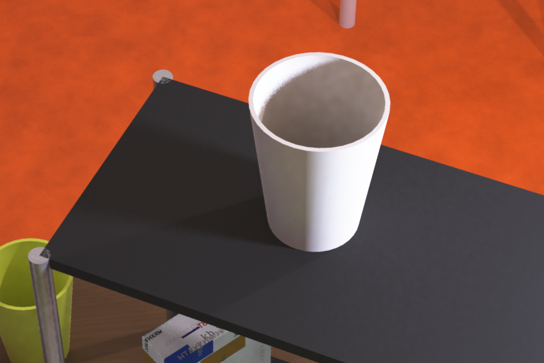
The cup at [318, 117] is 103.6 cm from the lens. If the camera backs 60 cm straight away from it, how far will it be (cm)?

163.6 cm

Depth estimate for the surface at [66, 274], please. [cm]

130.3 cm

